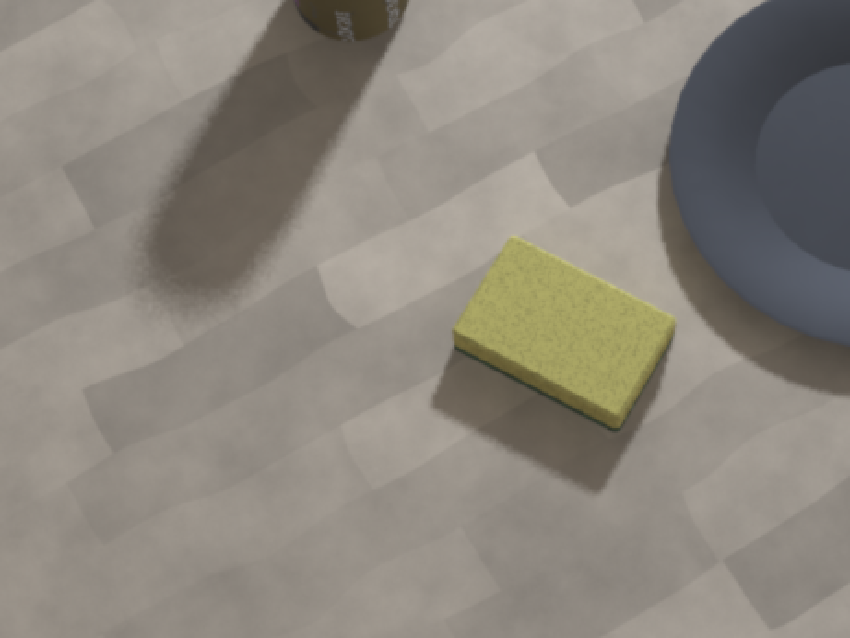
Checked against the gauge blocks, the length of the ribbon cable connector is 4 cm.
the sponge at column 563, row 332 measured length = 11 cm
